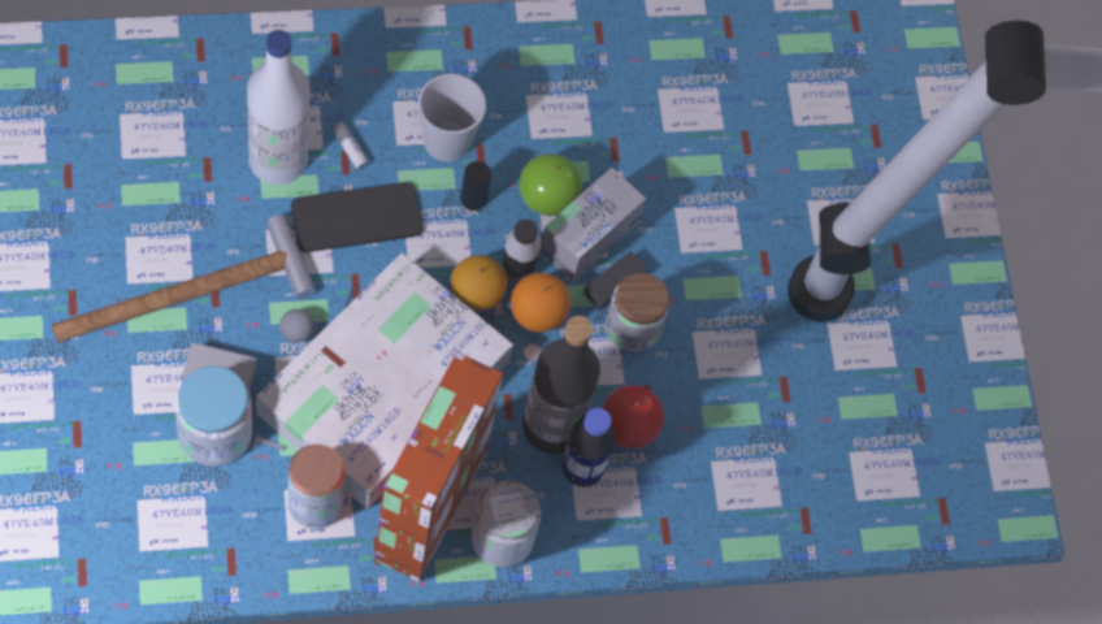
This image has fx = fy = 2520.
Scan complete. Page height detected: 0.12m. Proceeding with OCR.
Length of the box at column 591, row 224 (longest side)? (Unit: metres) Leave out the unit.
0.14
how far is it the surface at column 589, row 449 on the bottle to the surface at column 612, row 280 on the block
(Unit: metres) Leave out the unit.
0.29
